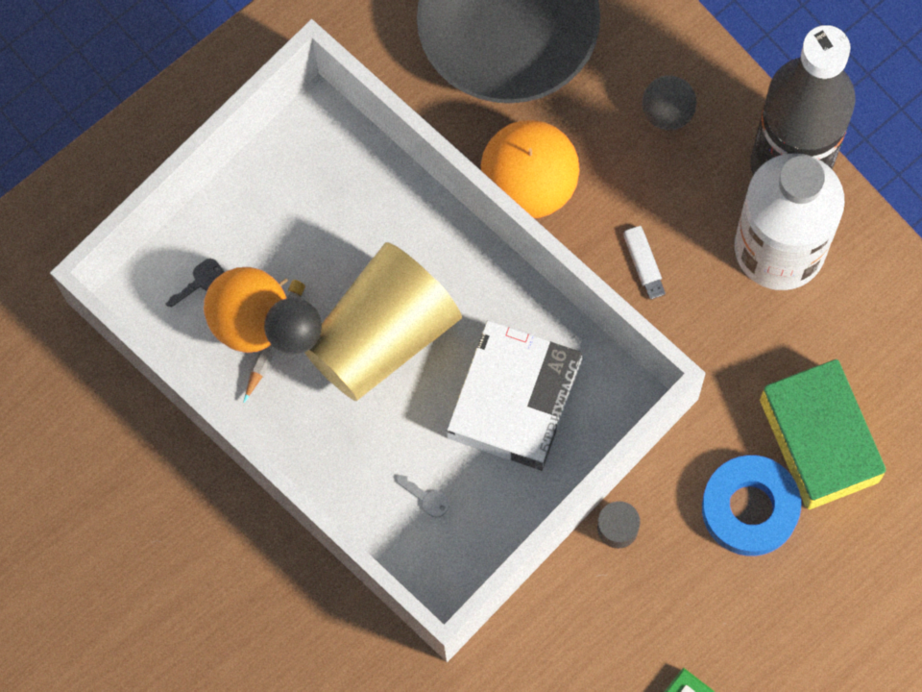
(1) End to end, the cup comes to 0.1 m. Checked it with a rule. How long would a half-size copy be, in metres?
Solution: 0.05
